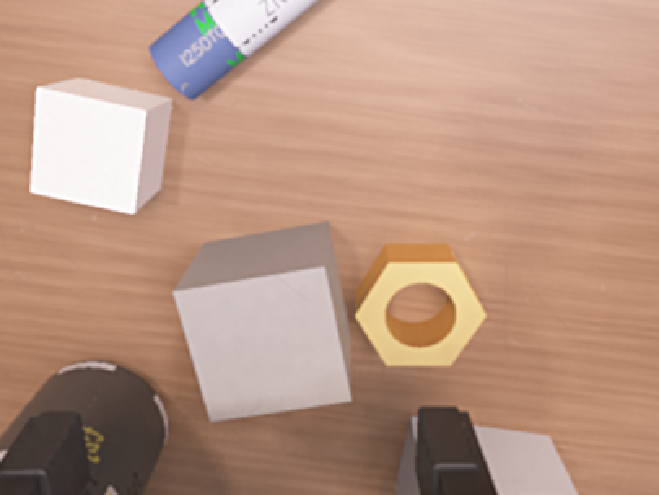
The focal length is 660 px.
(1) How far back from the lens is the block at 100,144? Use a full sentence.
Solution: Along the camera's viewing axis, the block at 100,144 is 19.6cm out.
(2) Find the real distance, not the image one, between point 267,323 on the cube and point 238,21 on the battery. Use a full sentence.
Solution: Measured in 3D, the distance from point 267,323 on the cube to point 238,21 on the battery is 8.9cm.
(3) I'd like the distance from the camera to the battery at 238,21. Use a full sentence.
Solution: Seen from the camera, the battery at 238,21 lies at a depth of 19.4cm.
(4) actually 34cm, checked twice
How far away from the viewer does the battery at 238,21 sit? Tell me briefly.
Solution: The battery at 238,21 sits 34cm from the camera.
